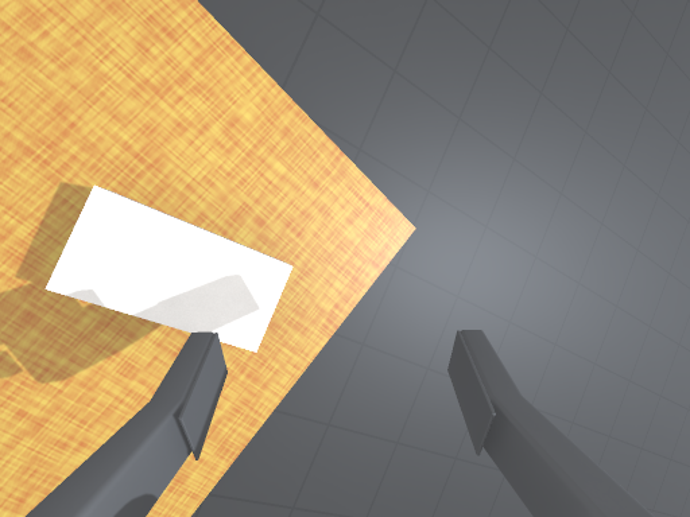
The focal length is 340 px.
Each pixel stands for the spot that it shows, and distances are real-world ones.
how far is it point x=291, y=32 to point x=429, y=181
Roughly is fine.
0.13 meters
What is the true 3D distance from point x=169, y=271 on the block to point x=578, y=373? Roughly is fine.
0.35 meters
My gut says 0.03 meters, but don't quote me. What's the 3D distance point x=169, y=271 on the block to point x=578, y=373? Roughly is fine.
0.35 meters
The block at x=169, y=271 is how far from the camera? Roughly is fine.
0.17 meters
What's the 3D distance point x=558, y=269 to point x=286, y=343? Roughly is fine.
0.24 meters
